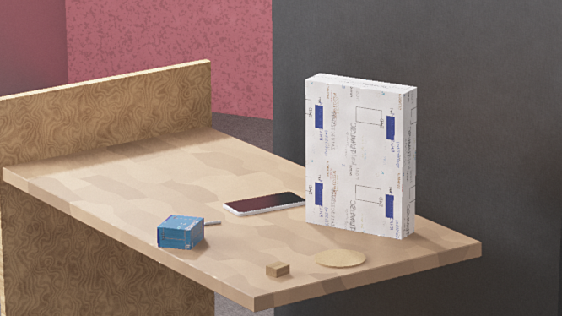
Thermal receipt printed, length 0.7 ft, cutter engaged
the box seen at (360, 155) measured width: 0.7 ft
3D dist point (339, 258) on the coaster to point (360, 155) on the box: 0.7 ft
